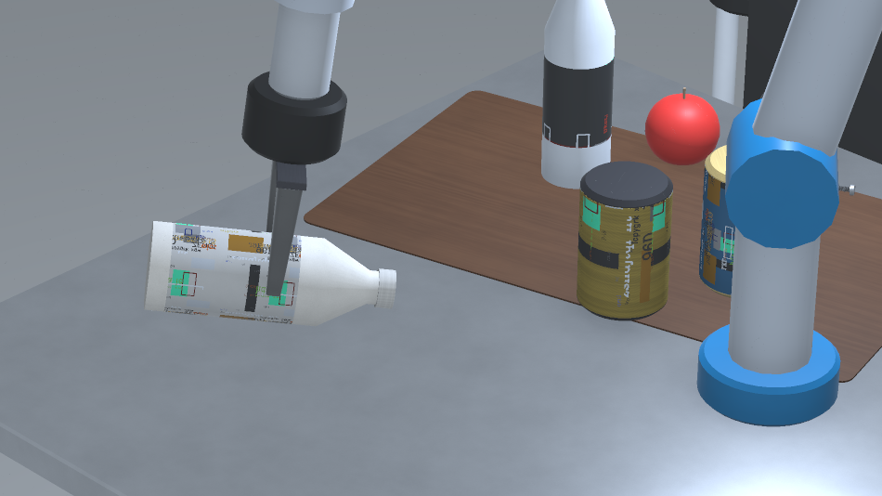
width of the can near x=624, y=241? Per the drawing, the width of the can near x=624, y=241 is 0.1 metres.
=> 0.1 metres
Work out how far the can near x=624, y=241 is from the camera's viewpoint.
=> 3.3 metres
